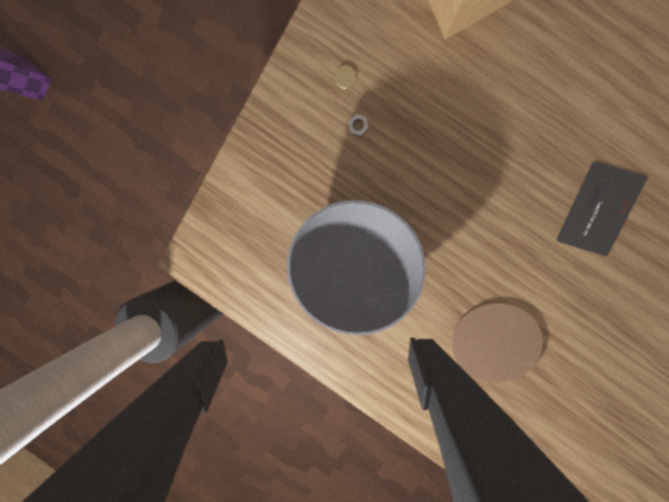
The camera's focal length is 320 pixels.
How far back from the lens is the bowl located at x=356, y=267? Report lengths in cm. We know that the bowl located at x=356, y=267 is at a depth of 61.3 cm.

61.3 cm.

